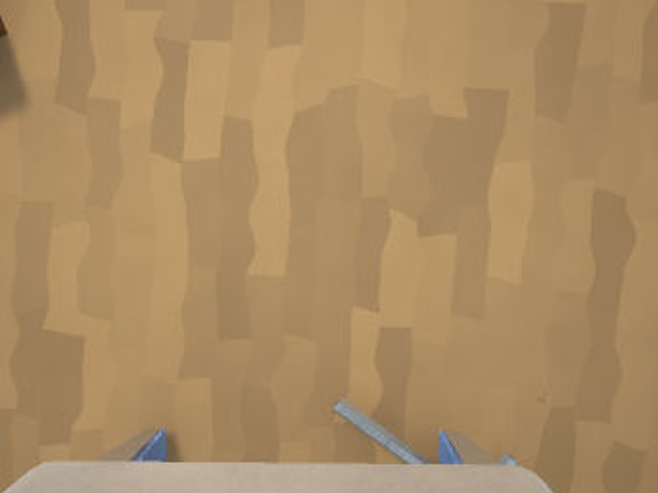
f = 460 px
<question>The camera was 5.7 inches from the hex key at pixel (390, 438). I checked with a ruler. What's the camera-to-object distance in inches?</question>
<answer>That's 5.7 inches.</answer>
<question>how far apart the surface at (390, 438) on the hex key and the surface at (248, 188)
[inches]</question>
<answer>3.6 inches</answer>
